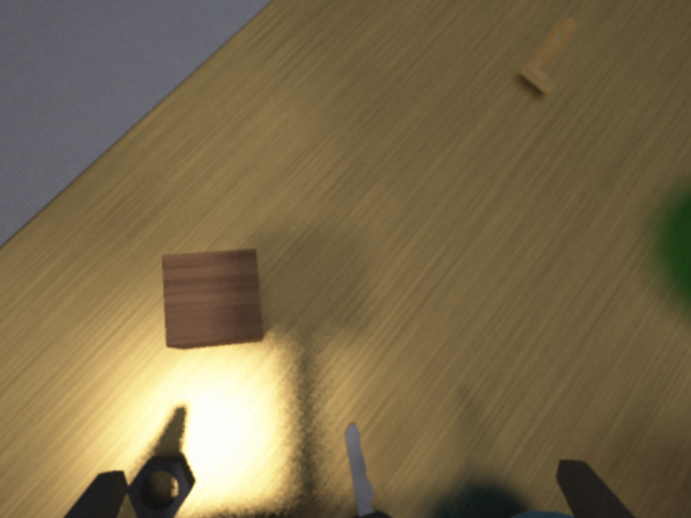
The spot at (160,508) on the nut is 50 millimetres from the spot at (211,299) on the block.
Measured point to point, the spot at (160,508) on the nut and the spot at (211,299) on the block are 50 millimetres apart.
